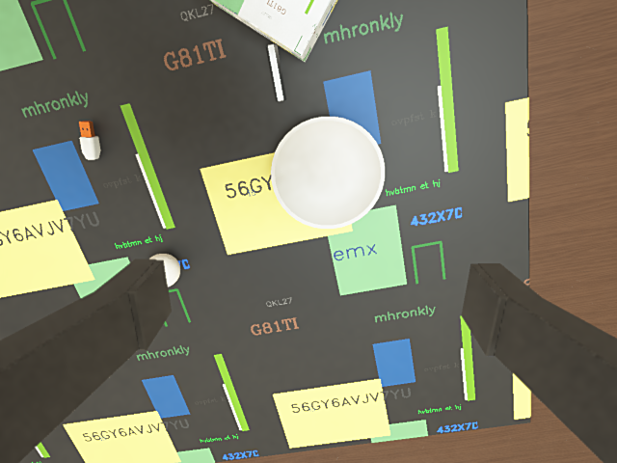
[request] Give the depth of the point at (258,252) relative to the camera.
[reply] Approx. 34.4 cm.
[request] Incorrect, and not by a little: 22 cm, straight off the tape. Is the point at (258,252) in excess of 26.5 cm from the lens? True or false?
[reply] False.
